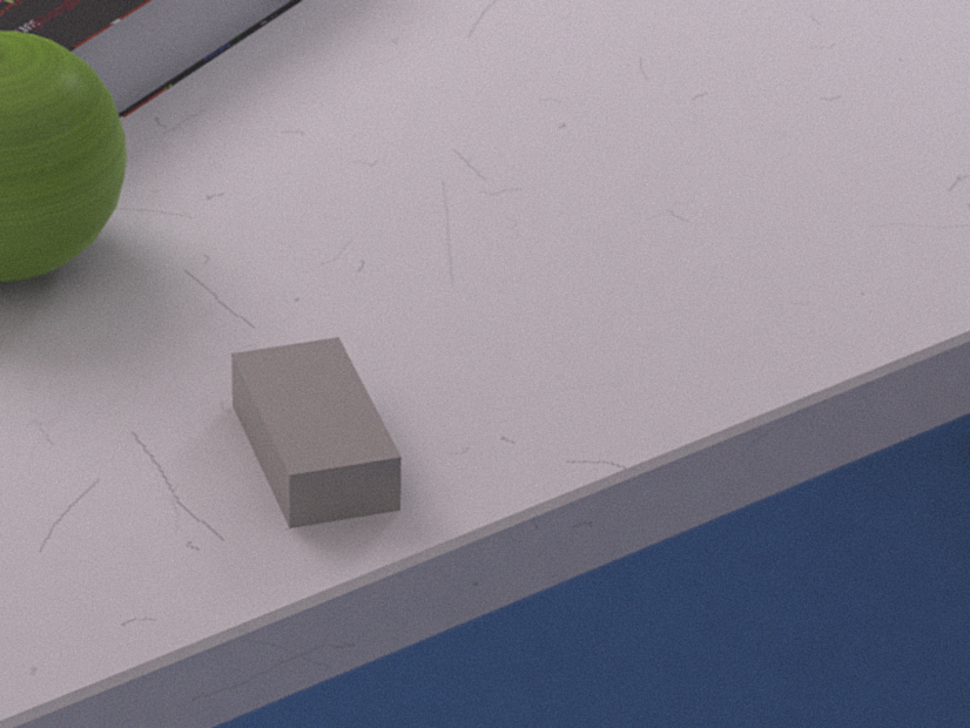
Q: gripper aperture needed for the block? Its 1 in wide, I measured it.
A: 1 in
